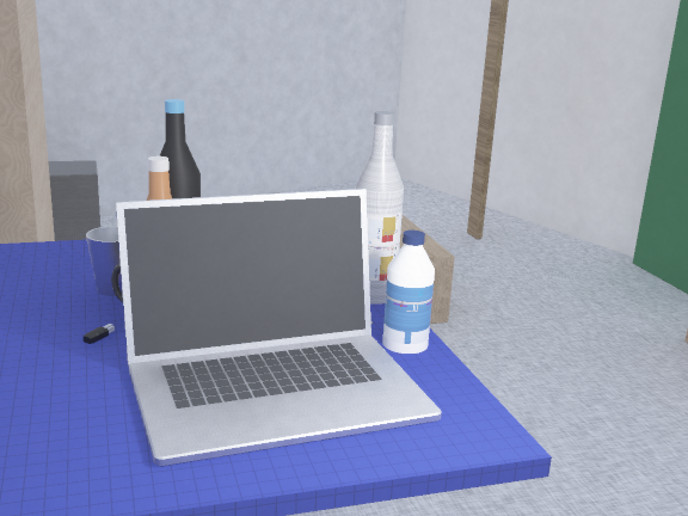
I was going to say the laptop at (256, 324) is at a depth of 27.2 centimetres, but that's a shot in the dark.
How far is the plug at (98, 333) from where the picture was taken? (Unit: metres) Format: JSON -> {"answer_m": 1.132}
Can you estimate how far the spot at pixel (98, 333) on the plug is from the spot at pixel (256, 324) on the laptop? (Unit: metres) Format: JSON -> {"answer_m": 0.225}
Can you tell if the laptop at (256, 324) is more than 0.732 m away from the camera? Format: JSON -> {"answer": true}
